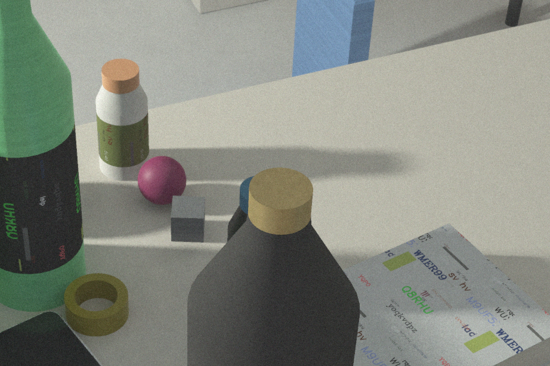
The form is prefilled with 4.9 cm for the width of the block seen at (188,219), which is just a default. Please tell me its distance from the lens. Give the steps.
True size ≈ 2.6 cm
Edges: (170, 218), (204, 219)
Apparent size = sqrt((204 - 170)^2 + (219 - 218)^2) = 34 px
Focal length ≈ 1290 px
Depth = focal length * true size / apparent size = 1290 * 2.6 / 34 = 98.6 cm
